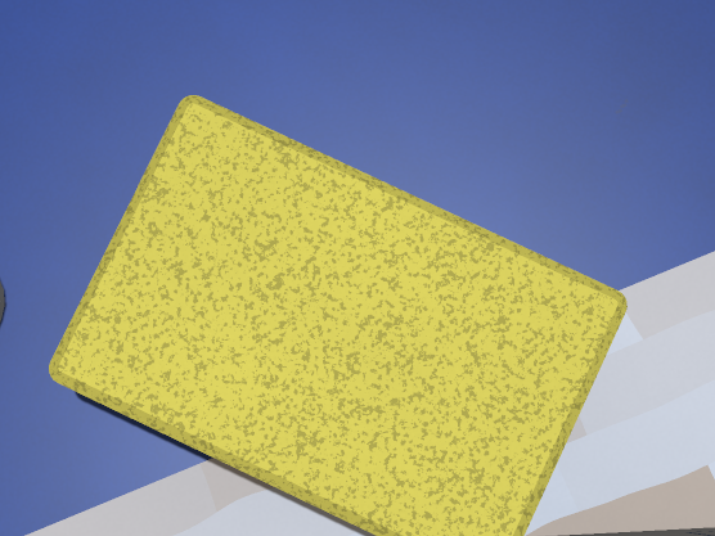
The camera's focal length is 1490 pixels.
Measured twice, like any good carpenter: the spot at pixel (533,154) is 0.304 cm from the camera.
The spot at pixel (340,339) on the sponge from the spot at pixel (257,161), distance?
Somewhere around 0.035 m.
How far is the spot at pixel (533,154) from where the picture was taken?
Roughly 0.304 m. The 0.304 cm figure must have the wrong number or unit.
